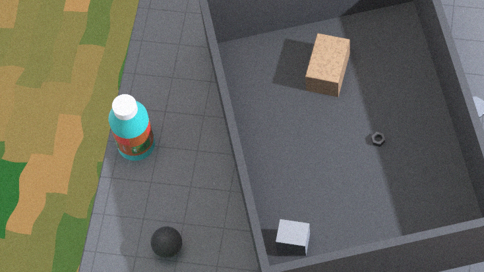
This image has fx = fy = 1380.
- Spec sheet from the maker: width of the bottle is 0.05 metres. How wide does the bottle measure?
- 0.05 metres
